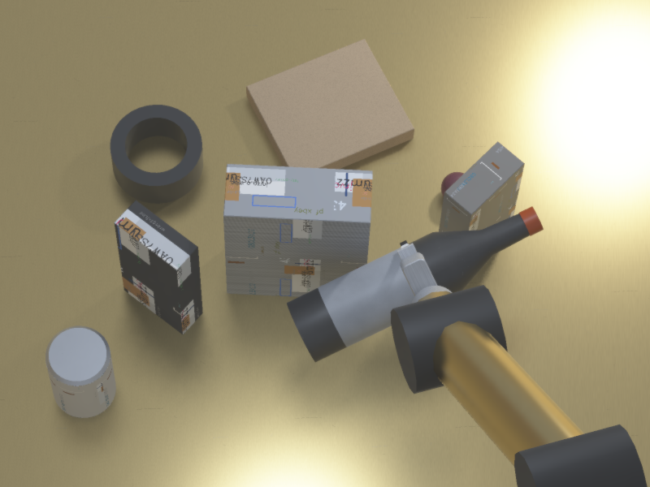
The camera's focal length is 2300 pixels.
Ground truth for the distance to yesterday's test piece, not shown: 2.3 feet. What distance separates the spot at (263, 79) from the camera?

9.4 feet

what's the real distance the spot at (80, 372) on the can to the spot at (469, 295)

1.7 feet

